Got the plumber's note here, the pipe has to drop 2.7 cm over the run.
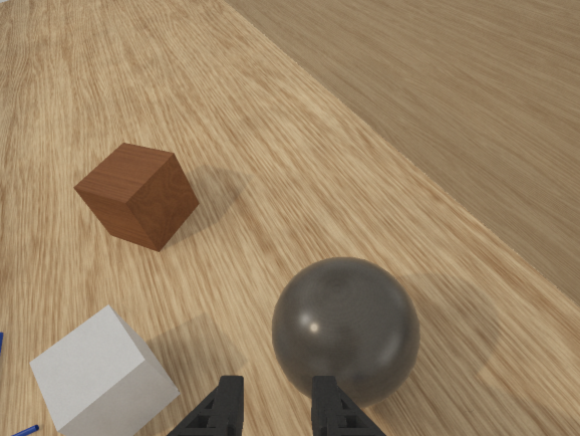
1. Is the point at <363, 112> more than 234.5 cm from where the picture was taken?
Nope
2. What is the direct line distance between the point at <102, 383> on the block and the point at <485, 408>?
I'd say 17.2 cm.
